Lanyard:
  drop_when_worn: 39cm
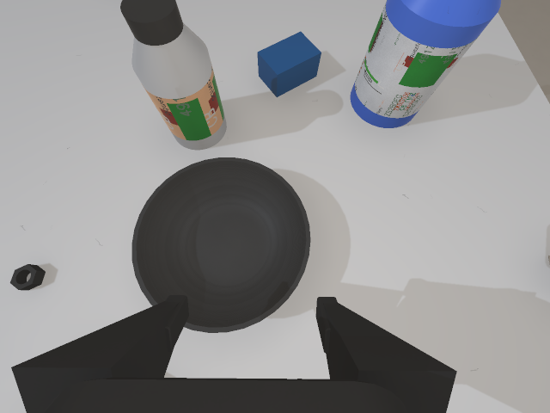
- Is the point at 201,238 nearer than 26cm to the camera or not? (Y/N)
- Y
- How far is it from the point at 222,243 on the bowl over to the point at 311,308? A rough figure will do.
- The distance from the point at 222,243 on the bowl to the point at 311,308 is 8cm.
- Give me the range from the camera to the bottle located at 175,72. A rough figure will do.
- Along the camera's viewing axis, the bottle located at 175,72 is 16cm out.
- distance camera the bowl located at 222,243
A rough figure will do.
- The bowl located at 222,243 sits 20cm from the camera.
